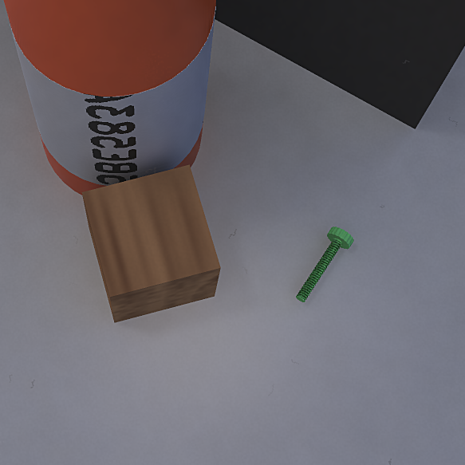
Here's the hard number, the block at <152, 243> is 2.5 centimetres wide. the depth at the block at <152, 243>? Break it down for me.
Physical span ≈ 2.5 cm (your figure)
Opposite edges: (97, 257), (208, 228)
Span in pixels = √((208 - 97)² + (257 - 228)²) = 115 px
Focal length ≈ 1030 px
Distance = focal length · physical span / span in pixels = 1030 · 2.5 / 115 = 22.4 cm
